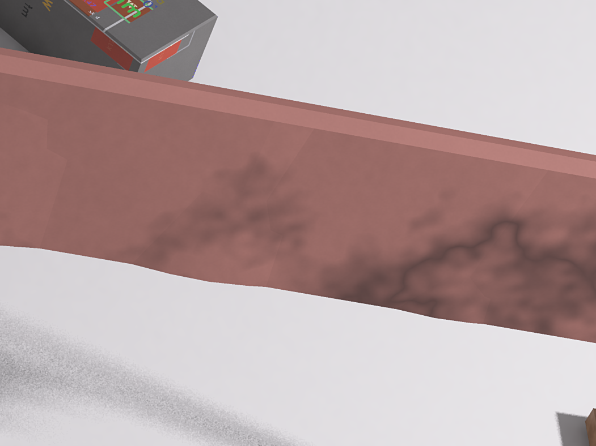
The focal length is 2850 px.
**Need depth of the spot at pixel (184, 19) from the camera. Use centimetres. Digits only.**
109.3

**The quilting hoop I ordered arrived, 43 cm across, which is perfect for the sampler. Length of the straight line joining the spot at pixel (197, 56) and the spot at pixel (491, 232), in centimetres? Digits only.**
28.5

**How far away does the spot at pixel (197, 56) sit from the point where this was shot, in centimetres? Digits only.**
111.3

